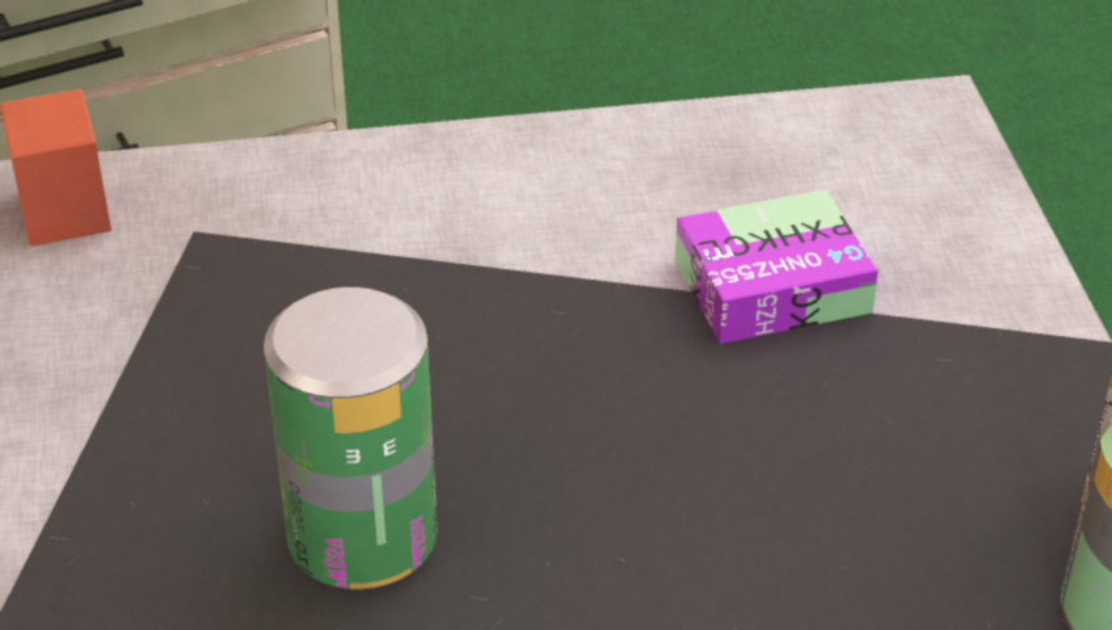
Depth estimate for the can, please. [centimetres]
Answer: 82.9 centimeters
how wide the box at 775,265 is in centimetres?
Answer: 8.8 centimeters
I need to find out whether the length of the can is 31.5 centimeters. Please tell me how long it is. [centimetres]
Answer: 13.2 centimeters
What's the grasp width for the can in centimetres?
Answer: 6.4 centimeters
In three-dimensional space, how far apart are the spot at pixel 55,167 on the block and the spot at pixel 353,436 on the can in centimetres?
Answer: 30.3 centimeters
